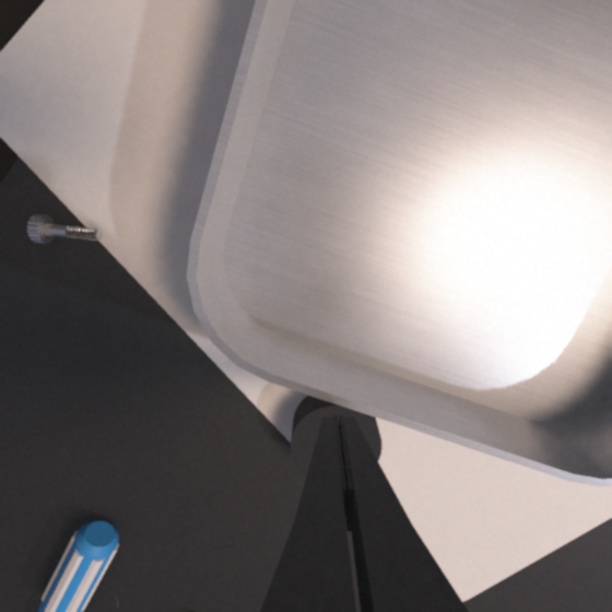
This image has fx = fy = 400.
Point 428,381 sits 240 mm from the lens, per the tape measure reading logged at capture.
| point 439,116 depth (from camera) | 203 mm. |
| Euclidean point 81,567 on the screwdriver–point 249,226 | 238 mm. |
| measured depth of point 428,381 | 240 mm. |
